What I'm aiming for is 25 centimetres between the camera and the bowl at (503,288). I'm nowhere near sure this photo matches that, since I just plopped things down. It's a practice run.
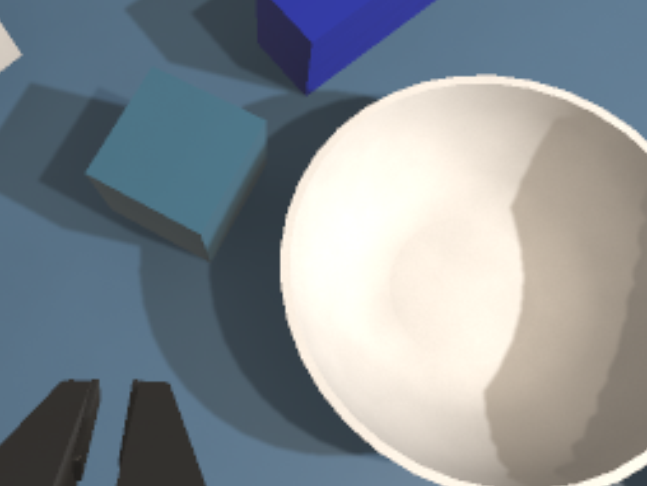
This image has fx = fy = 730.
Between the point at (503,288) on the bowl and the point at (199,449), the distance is 12 centimetres.
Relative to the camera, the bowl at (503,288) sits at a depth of 28 centimetres.
